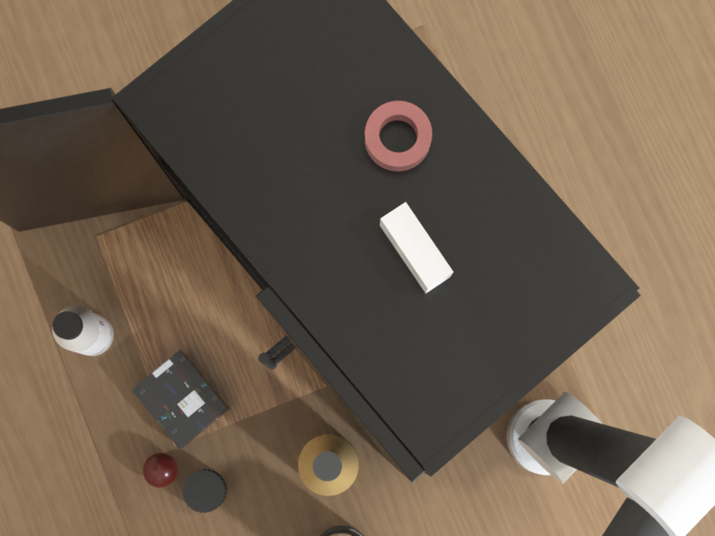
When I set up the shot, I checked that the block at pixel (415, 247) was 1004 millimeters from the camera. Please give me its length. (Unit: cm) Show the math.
Depth: about 100.4 cm (given)
Opposite edges: (391, 212), (440, 283)
Apparent span = sqrt((440 - 391)^2 + (283 - 212)^2) = 86 px
Focal length: about 1250 px
Actual span = depth * apparent span / focal length = 100.4 * 86 / 1250 = 6.9 cm
